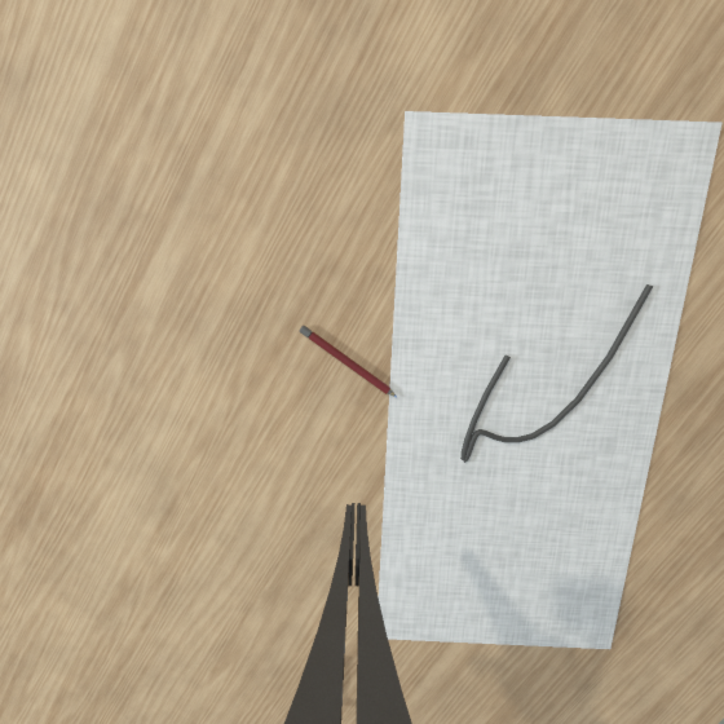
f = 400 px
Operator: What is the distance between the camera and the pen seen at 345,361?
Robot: Approx. 0.346 metres.
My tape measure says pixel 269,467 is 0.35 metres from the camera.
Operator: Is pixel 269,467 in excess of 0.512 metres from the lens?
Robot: No.
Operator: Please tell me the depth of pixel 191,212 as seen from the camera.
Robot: Approx. 0.305 metres.
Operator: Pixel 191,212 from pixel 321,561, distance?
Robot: Approx. 0.318 metres.
